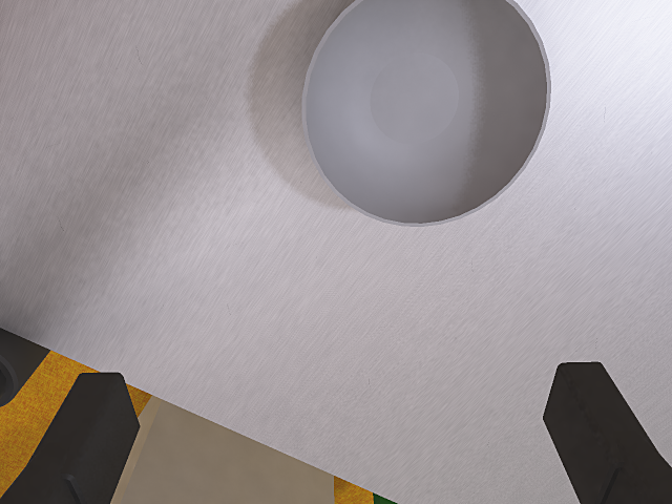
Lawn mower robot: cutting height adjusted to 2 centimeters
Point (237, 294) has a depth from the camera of 49.3 centimeters.
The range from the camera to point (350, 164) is 41.5 centimeters.
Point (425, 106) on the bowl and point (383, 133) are 4 centimeters apart.
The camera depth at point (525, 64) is 37 centimeters.
